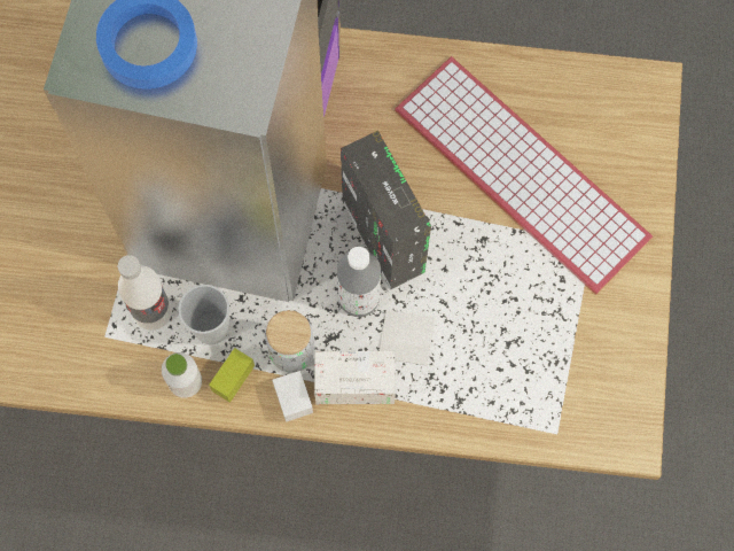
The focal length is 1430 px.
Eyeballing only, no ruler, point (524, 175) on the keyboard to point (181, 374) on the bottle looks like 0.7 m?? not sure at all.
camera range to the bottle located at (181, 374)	2.1 m.
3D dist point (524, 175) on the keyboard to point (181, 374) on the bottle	0.6 m.
